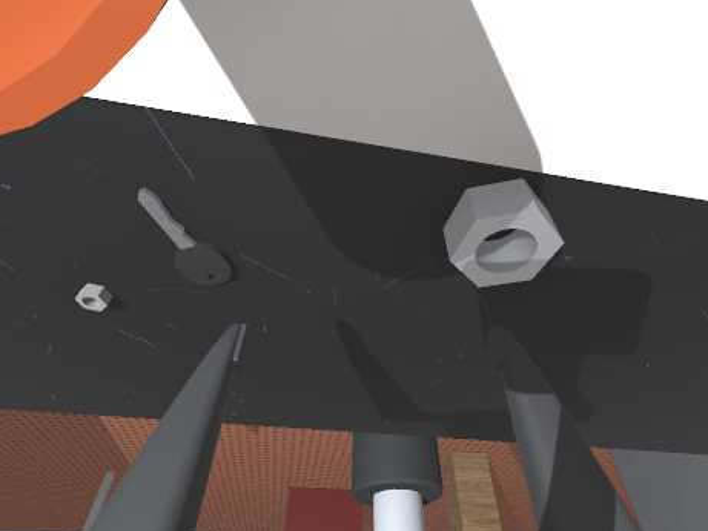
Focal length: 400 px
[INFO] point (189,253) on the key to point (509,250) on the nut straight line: 14.3cm
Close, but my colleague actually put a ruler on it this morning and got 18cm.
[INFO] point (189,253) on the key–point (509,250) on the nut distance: 18cm
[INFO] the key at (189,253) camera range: 23.5cm
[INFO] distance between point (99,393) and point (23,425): 288.7cm
